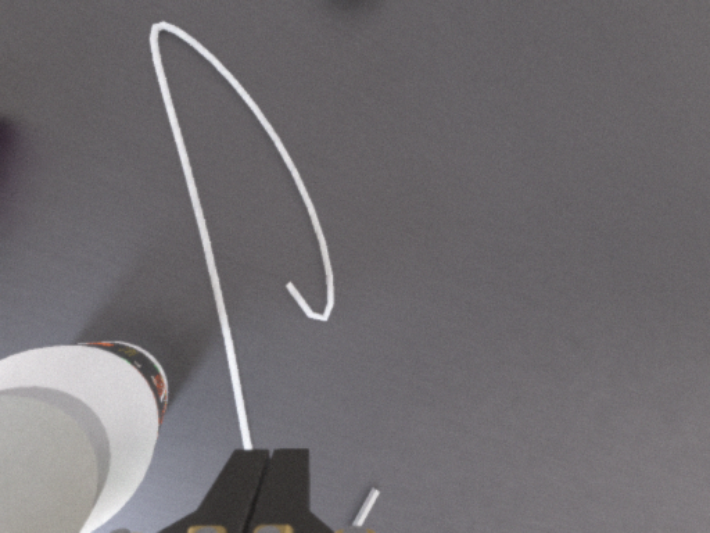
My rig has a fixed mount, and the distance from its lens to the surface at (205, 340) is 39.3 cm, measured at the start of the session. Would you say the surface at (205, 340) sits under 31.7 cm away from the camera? no
